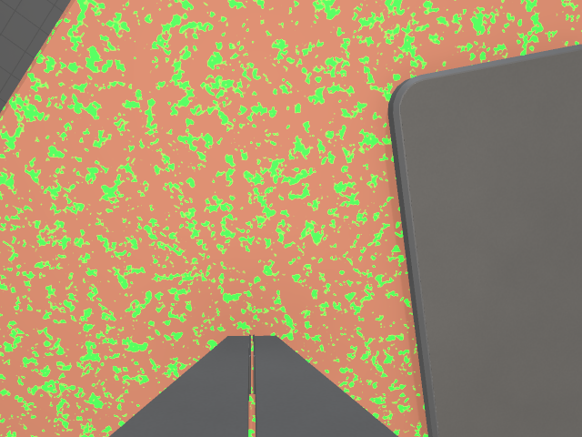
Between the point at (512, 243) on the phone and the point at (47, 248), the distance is 164 mm.
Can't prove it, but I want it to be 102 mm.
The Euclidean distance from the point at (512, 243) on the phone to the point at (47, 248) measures 164 mm.
